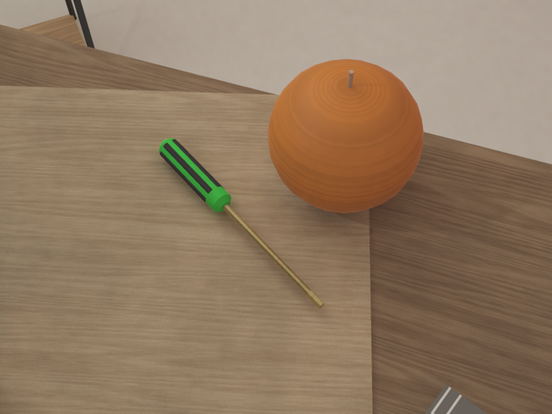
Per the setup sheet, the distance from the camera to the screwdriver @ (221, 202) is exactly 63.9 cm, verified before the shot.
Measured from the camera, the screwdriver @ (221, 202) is 63.9 cm away.
